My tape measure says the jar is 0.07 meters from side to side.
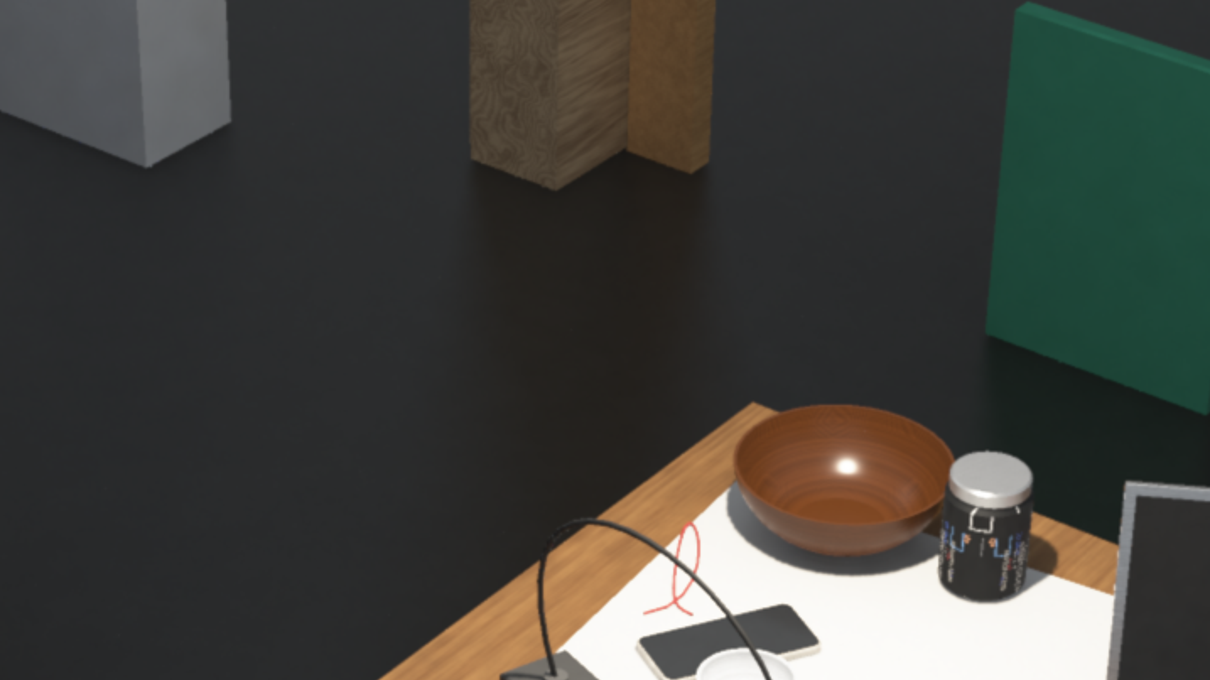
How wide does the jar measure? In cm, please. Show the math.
Physical size ≈ 7.0 cm (from the question)
There's nothing to calculate: the width is 7.0 cm.
